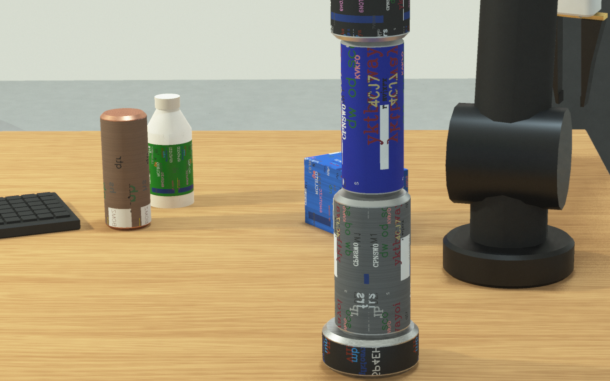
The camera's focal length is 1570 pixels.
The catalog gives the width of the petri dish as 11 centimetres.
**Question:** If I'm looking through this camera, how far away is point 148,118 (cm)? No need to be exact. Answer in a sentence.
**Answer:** It's 578 centimetres away.

